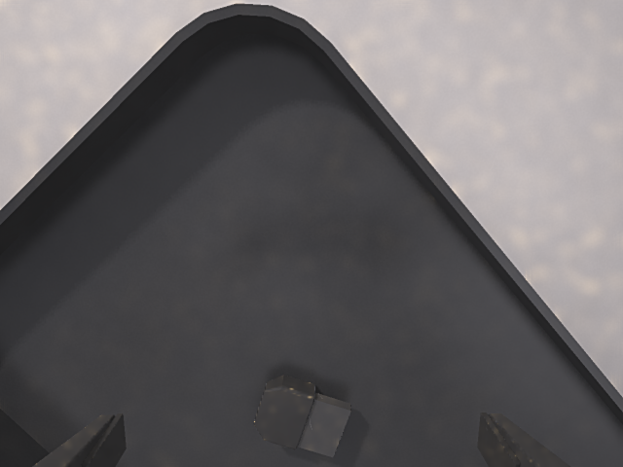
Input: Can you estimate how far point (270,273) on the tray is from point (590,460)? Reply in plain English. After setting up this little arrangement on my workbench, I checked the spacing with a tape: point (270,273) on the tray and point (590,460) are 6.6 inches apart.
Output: 6.6 inches
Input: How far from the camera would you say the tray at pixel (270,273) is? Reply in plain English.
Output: The camera is 6.9 inches from the tray at pixel (270,273).
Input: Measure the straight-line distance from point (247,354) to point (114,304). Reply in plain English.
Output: 2.4 inches
